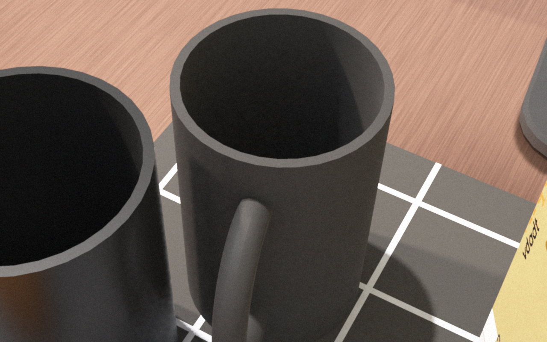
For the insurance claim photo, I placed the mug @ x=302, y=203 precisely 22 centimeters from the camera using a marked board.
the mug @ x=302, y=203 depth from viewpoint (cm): 22
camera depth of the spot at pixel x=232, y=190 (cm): 22
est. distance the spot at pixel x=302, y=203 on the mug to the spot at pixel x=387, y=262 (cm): 9
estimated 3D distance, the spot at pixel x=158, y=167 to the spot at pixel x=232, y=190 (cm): 11
